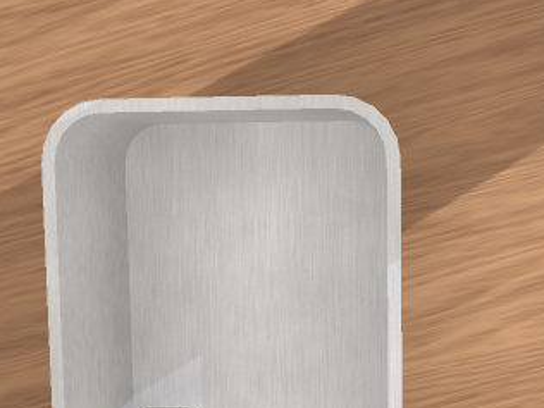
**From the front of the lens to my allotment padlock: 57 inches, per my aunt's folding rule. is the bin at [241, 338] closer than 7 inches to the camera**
No.

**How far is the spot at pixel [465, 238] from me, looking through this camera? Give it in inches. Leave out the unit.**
8

